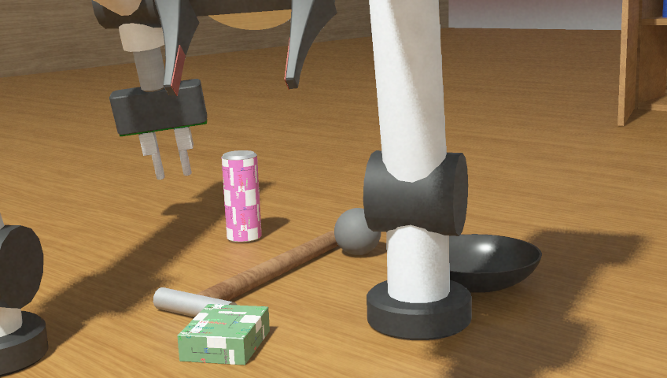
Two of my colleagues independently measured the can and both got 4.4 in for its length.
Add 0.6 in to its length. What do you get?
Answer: 5 in.
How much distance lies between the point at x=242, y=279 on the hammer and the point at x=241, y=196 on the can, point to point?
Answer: 7.4 in.
